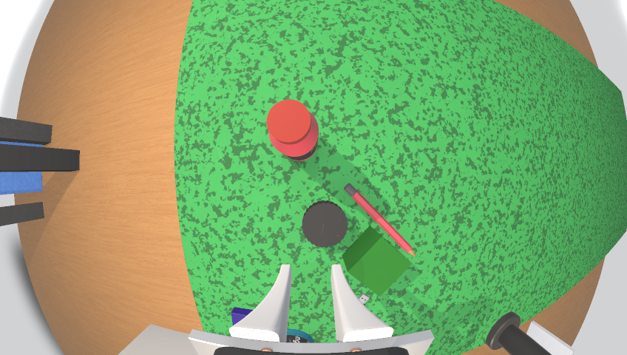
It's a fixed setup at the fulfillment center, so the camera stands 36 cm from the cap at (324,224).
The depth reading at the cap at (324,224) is 36 cm.
